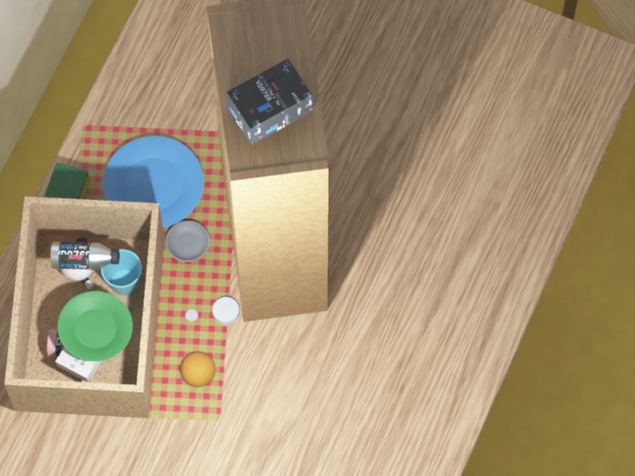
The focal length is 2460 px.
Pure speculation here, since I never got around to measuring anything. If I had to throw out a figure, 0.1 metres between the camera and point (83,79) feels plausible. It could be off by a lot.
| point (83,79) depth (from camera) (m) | 5.7 |
